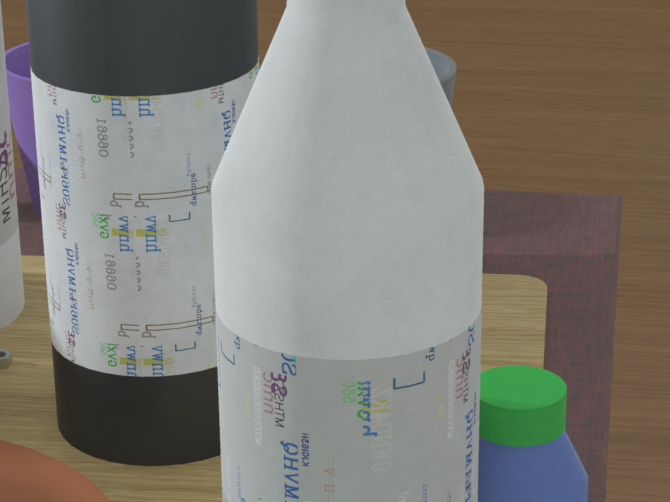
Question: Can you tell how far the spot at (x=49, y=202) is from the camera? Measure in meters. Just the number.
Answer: 0.748

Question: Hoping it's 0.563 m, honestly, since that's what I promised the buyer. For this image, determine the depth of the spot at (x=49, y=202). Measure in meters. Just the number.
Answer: 0.748

